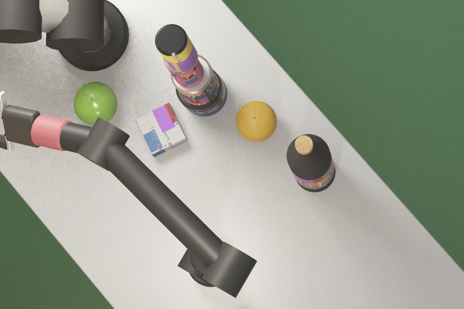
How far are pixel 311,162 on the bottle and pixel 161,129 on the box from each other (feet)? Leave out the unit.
1.2
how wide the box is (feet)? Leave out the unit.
0.2
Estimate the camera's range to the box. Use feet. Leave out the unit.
9.6
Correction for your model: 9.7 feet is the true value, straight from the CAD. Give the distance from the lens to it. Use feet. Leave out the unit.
9.7
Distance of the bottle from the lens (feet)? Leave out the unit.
8.9
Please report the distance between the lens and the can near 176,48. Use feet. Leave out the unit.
8.3
